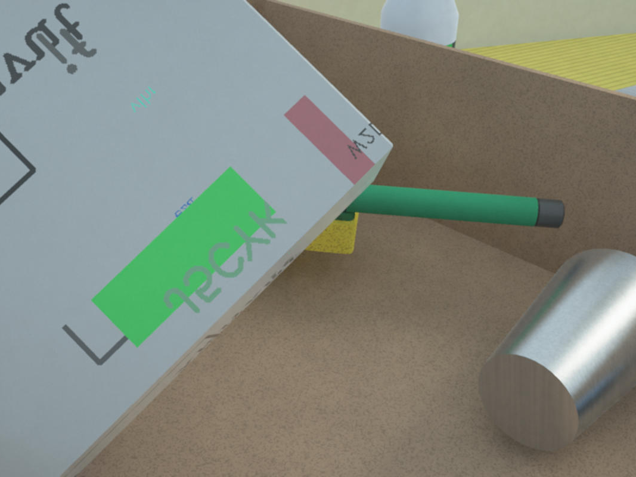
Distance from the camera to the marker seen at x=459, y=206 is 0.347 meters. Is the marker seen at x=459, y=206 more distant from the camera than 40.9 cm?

no

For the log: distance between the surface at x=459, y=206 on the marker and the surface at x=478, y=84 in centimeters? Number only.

8.9

